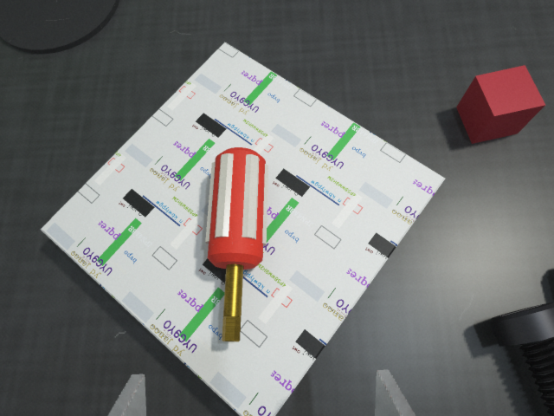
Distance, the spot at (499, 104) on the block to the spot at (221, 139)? approx. 14.5 cm
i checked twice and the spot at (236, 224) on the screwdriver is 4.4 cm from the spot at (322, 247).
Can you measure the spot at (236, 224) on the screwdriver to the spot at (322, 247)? 4.4 cm
